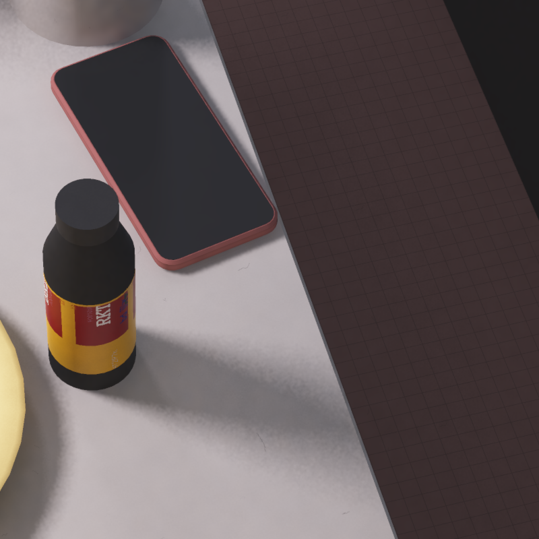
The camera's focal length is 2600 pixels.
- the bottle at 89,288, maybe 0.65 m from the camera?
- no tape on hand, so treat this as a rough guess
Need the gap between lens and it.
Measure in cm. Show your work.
Physical span ≈ 4.4 cm
Edge pixels: (44, 286), (135, 282)
Span in pixels = sqrt((135 - 44)^2 + (286 - 282)^2) = 91 px
Distance from the camera = focal length * physical span / span in pixels = 2600 * 4.4 / 91 = 125.7 cm
